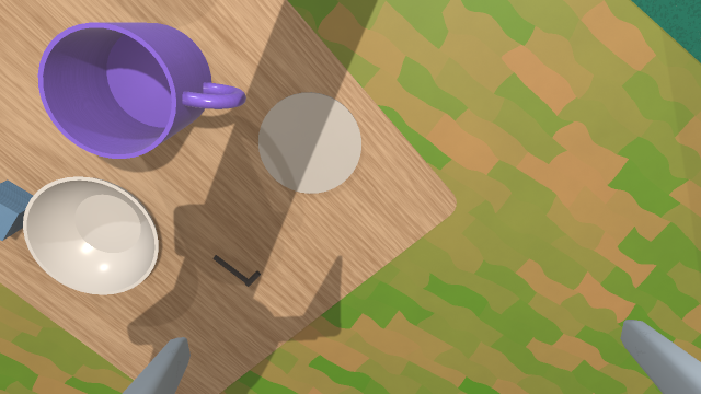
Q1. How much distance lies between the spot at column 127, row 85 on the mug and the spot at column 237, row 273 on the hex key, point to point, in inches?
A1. A string stretched from the spot at column 127, row 85 on the mug to the spot at column 237, row 273 on the hex key would measure 7.5 inches.

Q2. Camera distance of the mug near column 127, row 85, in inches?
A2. The range from the camera to the mug near column 127, row 85 is 14.6 inches.

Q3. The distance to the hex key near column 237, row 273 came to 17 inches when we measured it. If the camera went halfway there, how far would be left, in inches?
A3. That comes to 8.5 inches.

